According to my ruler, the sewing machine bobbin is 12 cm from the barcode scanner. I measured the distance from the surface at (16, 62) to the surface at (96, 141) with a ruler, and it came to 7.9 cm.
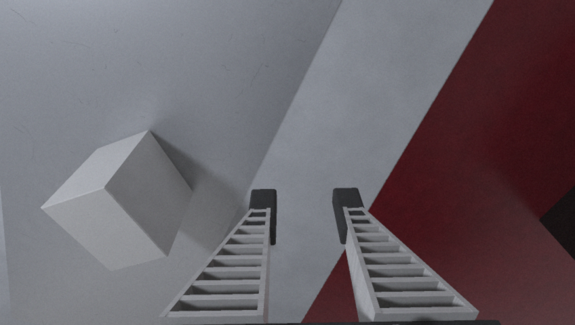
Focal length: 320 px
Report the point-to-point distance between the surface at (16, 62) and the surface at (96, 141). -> 7.9 cm.
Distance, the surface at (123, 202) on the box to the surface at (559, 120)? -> 152.6 cm.
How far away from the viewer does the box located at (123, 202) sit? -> 21.9 cm.
